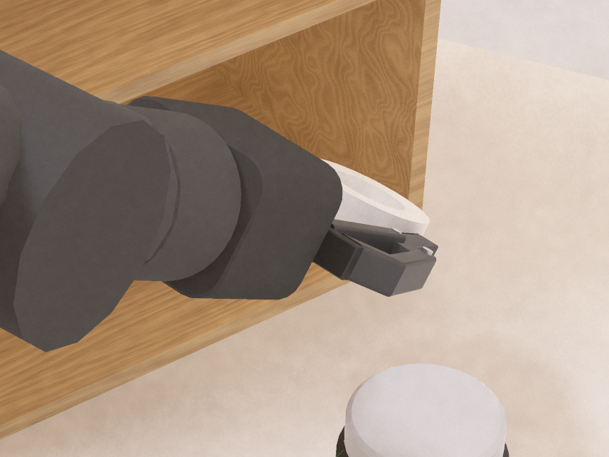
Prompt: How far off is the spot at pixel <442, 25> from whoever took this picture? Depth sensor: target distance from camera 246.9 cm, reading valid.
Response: 246.9 cm

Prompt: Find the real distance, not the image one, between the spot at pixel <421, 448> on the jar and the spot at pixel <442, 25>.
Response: about 155.5 cm

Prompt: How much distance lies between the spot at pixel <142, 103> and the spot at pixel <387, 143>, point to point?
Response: about 23.8 cm

